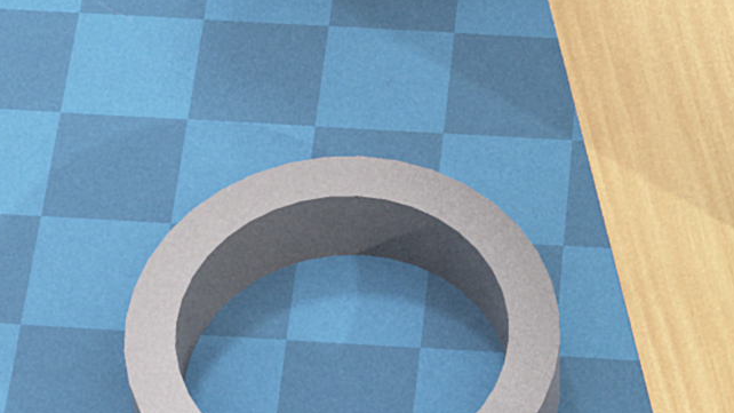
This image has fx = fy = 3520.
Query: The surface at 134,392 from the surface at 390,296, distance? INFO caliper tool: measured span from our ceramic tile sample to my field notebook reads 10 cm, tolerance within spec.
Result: 7.4 cm.
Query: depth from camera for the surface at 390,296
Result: 83.4 cm.
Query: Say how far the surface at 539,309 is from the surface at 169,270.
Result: 8.6 cm.
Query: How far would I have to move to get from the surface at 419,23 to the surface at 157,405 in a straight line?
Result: 14.2 cm.
